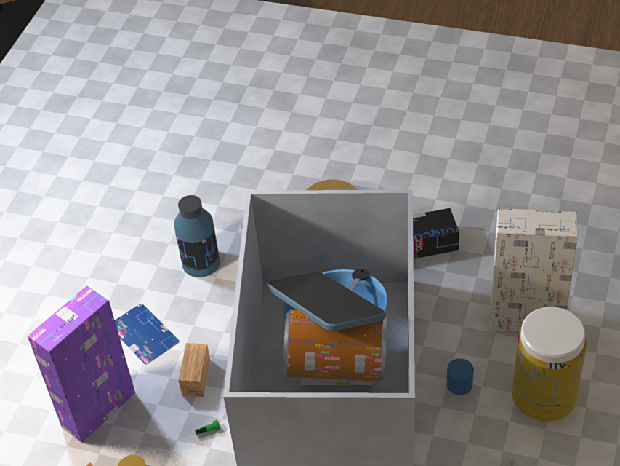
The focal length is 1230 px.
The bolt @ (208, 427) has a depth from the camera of 1.46 m.
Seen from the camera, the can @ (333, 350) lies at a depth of 1.32 m.
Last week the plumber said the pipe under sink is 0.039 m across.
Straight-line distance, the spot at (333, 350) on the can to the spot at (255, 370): 0.22 m.
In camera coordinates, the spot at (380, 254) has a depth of 1.56 m.
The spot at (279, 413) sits 1.31 m from the camera.
